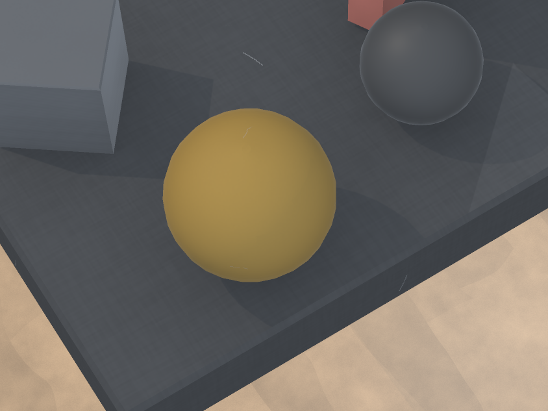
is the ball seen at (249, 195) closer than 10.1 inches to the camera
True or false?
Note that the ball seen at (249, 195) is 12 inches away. False.
